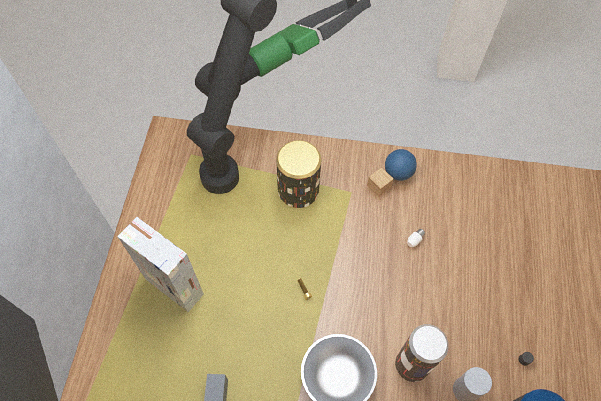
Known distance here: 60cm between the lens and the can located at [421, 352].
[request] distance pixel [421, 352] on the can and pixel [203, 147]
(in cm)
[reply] 35.1 centimetres
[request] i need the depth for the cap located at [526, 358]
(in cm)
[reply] 68.8 centimetres
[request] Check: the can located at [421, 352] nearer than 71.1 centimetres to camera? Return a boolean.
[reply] True
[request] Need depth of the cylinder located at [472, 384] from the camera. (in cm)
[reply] 63.3 centimetres
